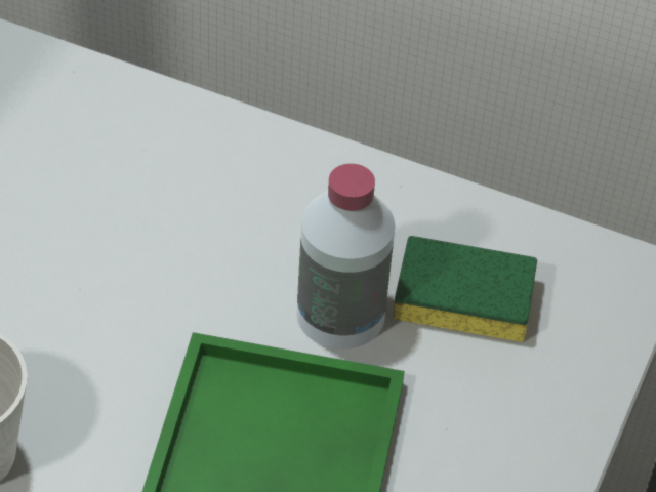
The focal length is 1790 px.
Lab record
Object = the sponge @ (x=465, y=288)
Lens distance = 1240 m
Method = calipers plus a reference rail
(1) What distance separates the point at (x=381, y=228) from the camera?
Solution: 1167 millimeters
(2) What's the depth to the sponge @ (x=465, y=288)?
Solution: 1240 m can't be right. It looks like about 1240 millimeters.
